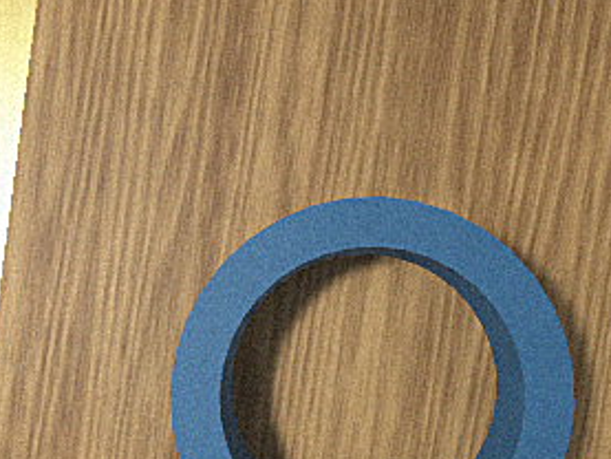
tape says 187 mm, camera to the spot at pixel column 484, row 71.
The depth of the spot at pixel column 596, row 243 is 181 mm.
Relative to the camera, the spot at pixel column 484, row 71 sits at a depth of 187 mm.
